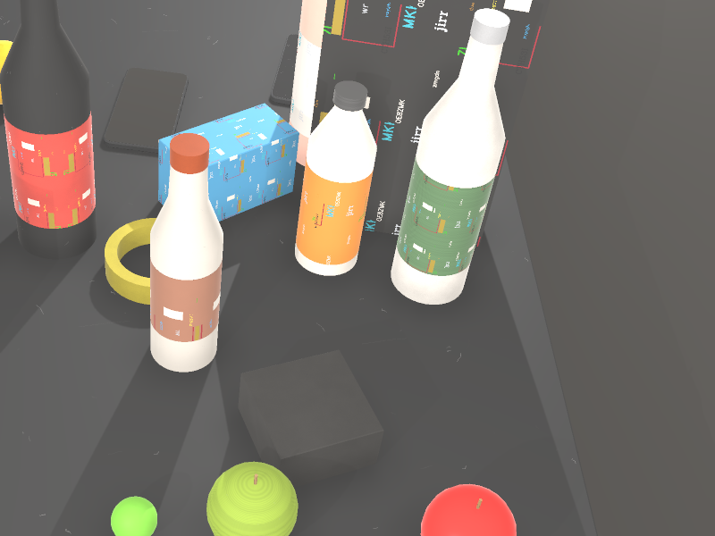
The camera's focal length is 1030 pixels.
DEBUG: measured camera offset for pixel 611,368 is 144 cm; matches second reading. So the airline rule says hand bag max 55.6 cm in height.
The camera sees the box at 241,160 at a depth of 104.6 cm.
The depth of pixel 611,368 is 144 cm.
